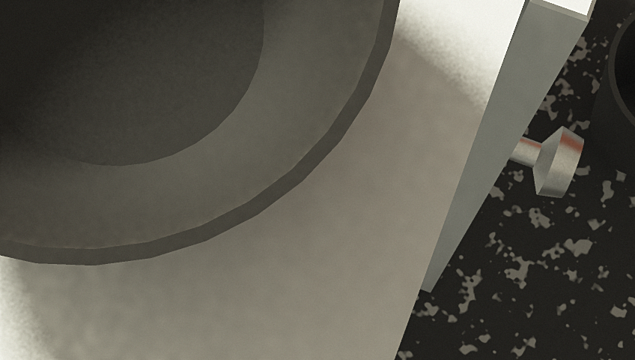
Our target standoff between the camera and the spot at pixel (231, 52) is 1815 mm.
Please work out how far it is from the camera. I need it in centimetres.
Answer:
Approximately 26.2 cm.
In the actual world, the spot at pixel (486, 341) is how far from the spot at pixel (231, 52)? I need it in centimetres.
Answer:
Approximately 39.7 cm.
